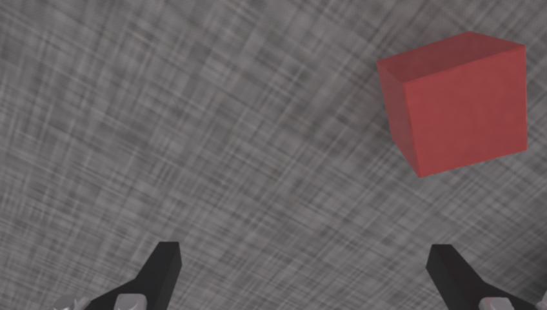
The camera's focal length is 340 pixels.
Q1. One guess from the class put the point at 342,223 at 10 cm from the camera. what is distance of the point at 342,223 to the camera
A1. 14.7 cm

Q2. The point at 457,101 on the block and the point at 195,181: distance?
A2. 9.9 cm

